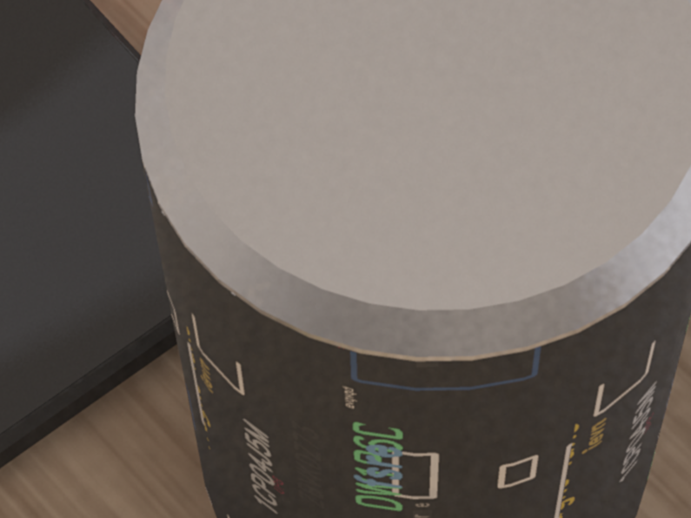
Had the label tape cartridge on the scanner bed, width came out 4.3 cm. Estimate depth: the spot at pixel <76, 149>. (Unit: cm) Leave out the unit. 37.9
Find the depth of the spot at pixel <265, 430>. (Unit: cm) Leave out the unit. 28.4
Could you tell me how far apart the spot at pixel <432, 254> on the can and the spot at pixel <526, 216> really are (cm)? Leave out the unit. 1.2
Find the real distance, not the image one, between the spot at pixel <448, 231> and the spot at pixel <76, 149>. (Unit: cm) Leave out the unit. 14.1
